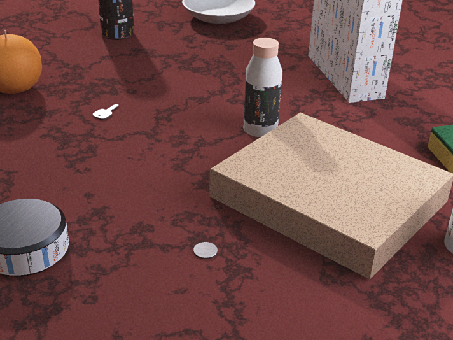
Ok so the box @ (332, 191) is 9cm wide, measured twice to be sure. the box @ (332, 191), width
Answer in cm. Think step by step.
Physical size ≈ 9.0 cm (given)
So the width is 9.0 cm.
